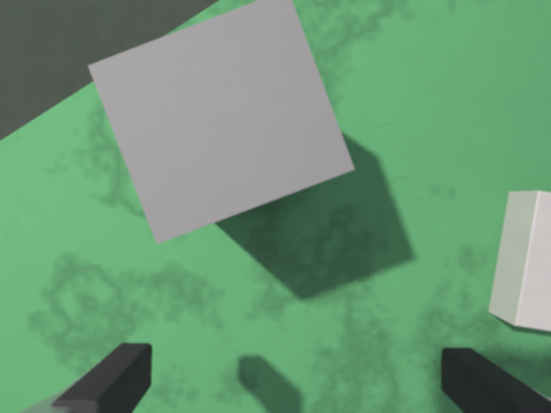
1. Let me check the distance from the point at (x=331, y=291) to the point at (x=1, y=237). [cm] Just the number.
17.3
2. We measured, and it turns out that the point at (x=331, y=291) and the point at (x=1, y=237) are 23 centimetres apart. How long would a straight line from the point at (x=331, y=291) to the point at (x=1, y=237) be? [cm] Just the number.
23
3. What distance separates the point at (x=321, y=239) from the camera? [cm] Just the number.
22.5
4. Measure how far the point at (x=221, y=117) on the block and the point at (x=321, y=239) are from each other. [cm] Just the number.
13.2
